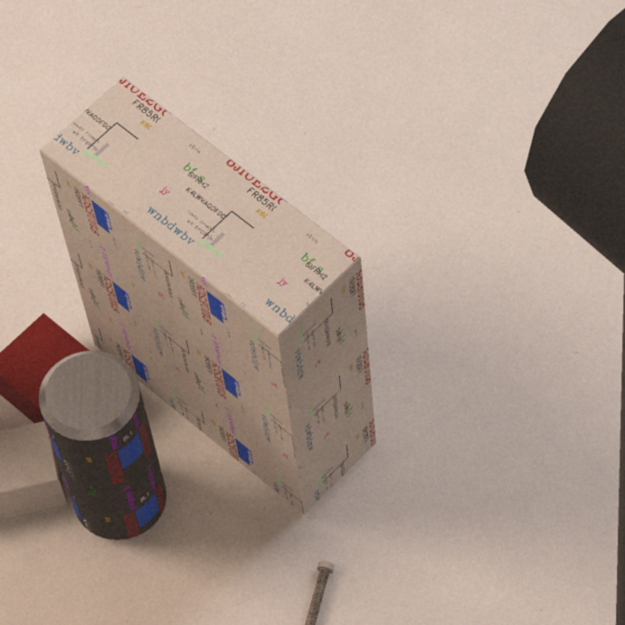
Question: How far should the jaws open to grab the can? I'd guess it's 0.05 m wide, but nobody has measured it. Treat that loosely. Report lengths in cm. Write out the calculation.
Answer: Distance from the camera ≈ 132.5 cm
Edges: (58, 460), (150, 430)
Size in the image = √((150 - 58)² + (460 - 430)²) = 97 px
Focal length ≈ 2480 px
Physical size = distance from the camera × size in the image / focal length = 132.5 × 97 / 2480 = 5.2 cm
